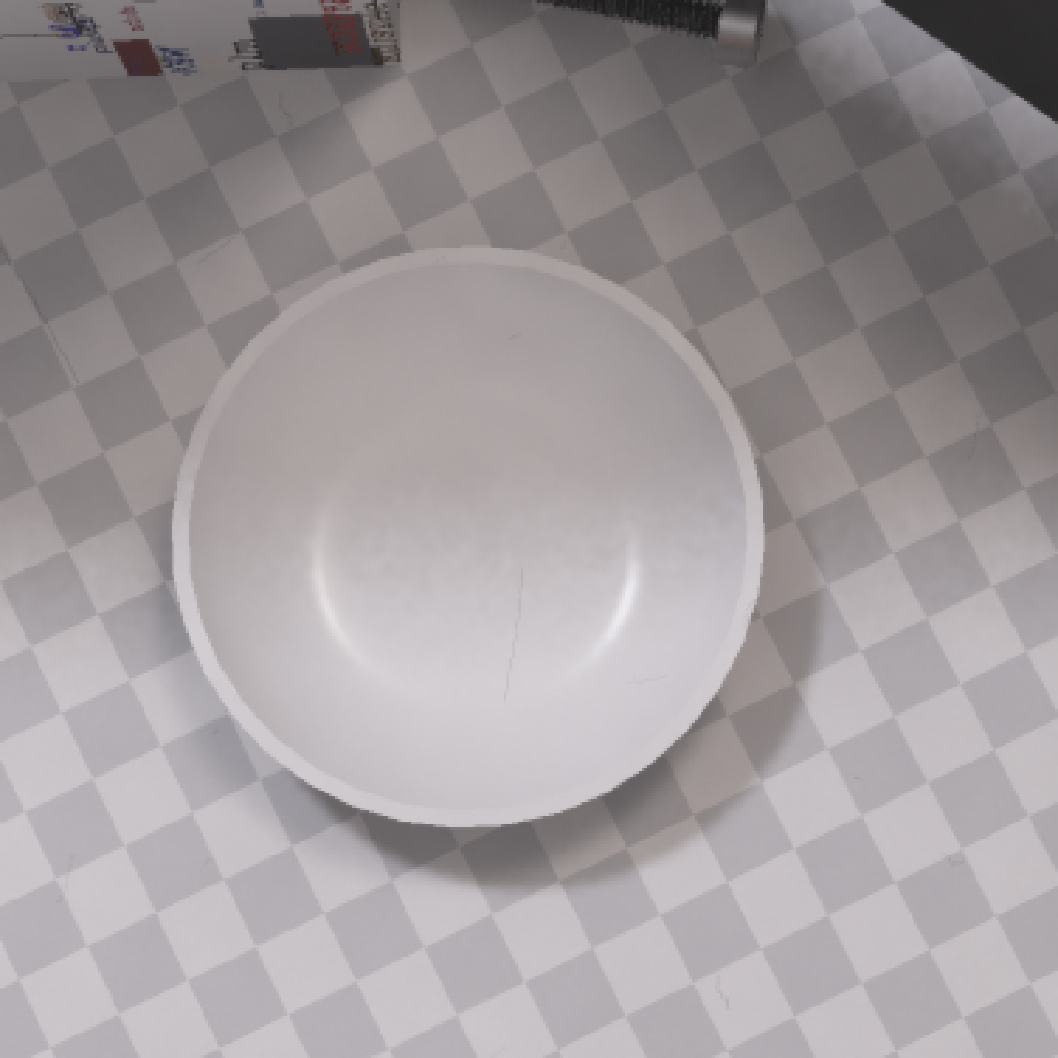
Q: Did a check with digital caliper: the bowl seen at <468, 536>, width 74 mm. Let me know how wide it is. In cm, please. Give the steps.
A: True size = 7.4 cm (your figure)
There's nothing to calculate: the width is 7.4 cm.
